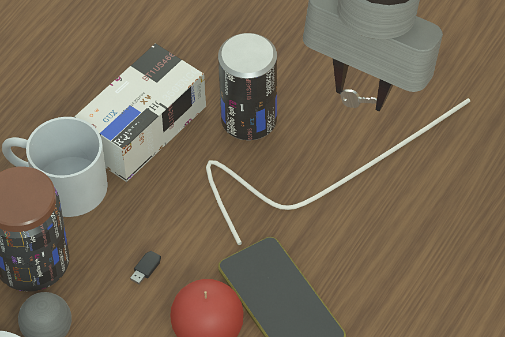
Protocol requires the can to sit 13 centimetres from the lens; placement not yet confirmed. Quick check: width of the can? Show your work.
Depth ≈ 193.9 cm
Edges: (219, 86), (277, 86)
Size in the image = 277 - 219 = 58 px
Focal length ≈ 1720 px
Physical size = depth * size in the image / focal length = 193.9 * 58 / 1720 = 6.5 cm
